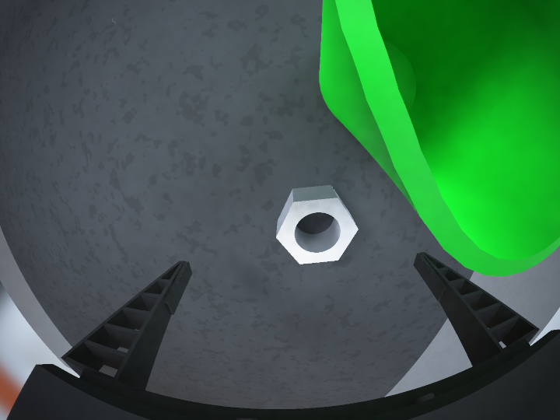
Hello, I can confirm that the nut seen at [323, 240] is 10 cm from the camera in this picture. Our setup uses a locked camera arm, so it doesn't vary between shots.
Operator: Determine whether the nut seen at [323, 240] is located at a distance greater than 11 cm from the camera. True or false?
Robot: False.
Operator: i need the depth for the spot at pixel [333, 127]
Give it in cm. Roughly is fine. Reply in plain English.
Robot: The z-distance from the camera to the spot at pixel [333, 127] is 9 cm.
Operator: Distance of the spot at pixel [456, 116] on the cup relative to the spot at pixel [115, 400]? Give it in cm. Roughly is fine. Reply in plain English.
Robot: The distance from the spot at pixel [456, 116] on the cup to the spot at pixel [115, 400] is 11 cm.
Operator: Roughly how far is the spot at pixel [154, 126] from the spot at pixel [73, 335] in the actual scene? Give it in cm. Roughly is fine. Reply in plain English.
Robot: Taking depth into account, the spot at pixel [154, 126] and the spot at pixel [73, 335] are 31 cm apart.
